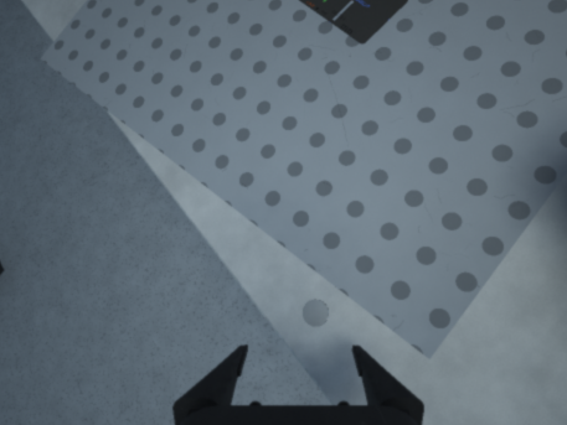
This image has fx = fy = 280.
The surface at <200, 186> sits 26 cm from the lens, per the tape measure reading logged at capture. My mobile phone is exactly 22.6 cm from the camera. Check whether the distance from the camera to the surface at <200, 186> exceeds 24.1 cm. Yes
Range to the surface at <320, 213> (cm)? About 22 cm
